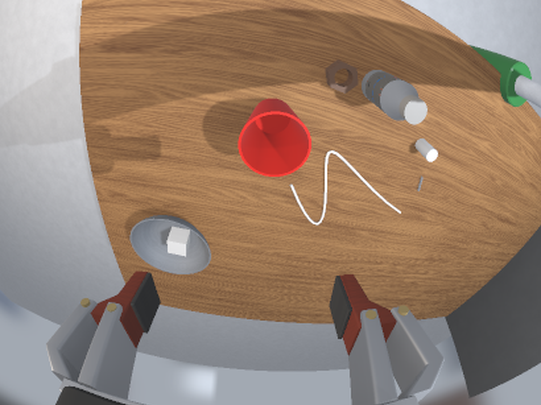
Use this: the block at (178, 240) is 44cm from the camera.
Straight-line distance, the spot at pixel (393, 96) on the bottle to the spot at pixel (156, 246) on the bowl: 50.2cm.
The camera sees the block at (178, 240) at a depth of 44cm.
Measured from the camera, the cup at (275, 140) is 33.5cm away.
